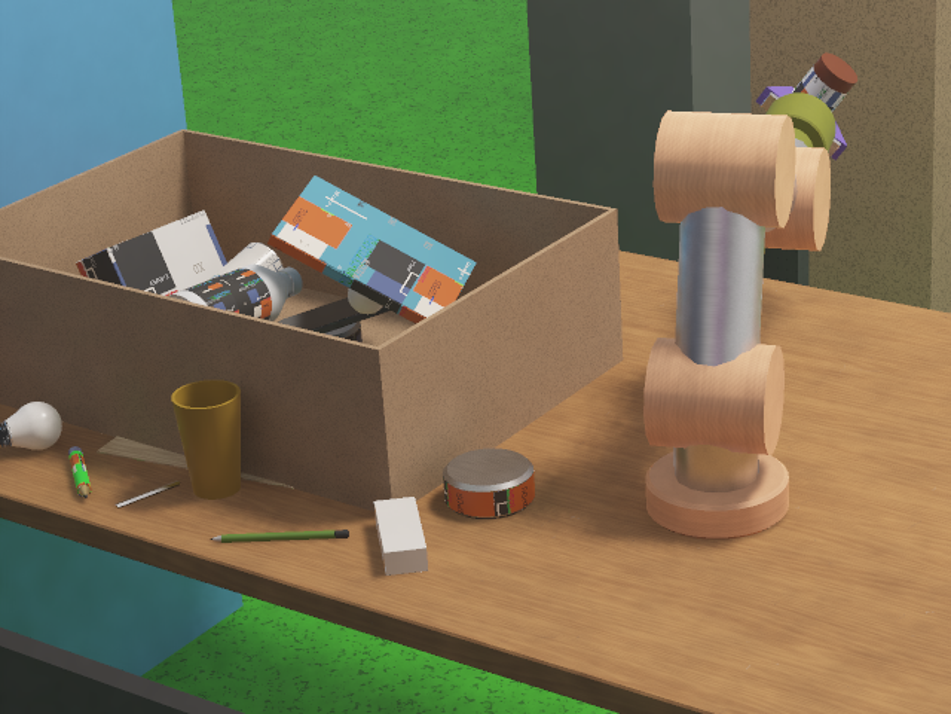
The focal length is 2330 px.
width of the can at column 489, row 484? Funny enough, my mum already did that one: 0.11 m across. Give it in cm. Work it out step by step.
Real size = 11.0 cm (as stated)
Answer: 11.0 cm
